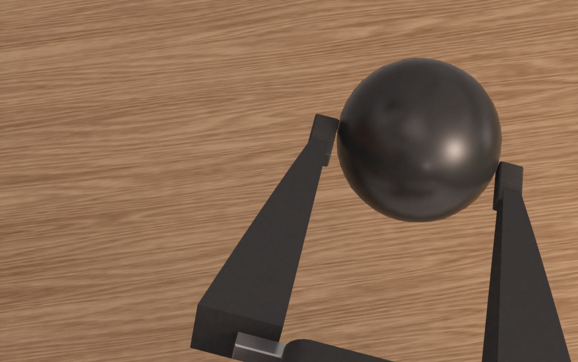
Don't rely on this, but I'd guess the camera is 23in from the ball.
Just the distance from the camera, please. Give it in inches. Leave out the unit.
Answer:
16.2
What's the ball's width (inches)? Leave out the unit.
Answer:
2.5
